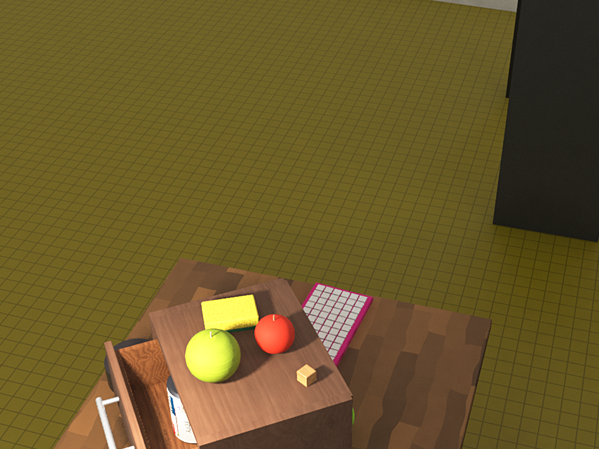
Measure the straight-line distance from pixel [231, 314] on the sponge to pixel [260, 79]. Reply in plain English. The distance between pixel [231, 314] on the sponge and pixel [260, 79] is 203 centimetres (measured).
I get 203 centimetres.
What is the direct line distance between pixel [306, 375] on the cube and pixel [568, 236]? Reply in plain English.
I get 150 centimetres.
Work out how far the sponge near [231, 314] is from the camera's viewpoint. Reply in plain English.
It's 116 centimetres away.
